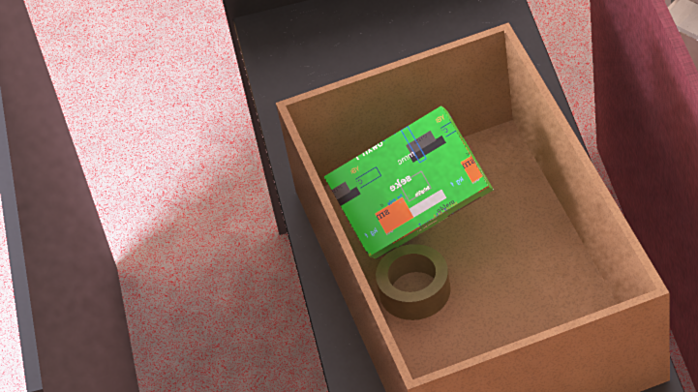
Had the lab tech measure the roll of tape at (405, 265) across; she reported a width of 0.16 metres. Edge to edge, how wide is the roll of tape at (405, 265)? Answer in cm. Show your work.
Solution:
Real size = 16.0 cm (your figure)
So the width is 16.0 cm.
